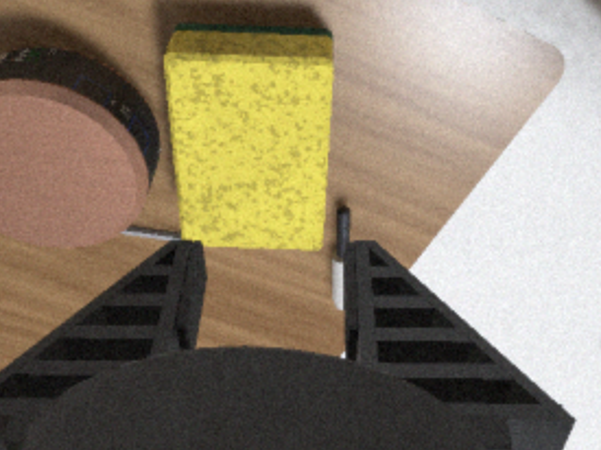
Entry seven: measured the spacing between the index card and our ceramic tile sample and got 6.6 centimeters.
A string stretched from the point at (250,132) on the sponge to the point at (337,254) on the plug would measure 9.6 centimeters.
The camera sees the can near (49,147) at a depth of 26.8 centimeters.
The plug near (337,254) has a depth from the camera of 34.1 centimeters.
